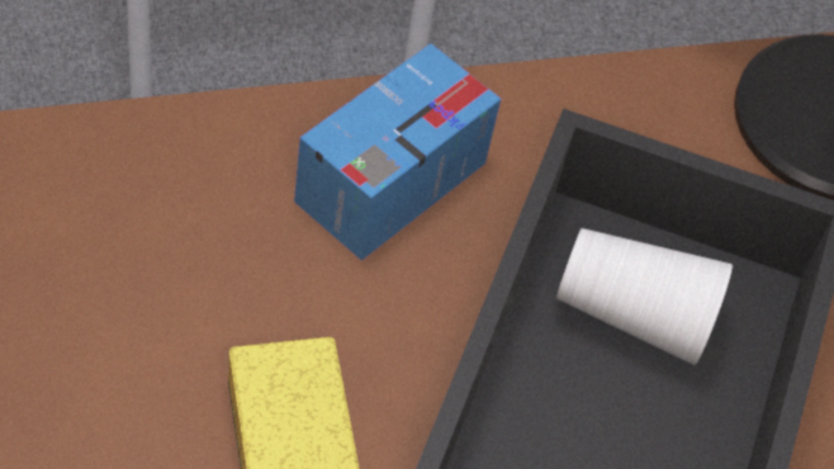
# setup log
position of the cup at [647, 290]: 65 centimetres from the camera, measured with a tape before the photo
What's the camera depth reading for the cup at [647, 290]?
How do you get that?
Depth ≈ 65.0 cm (from the question)
No estimate is needed, so the answer is 65.0 cm.
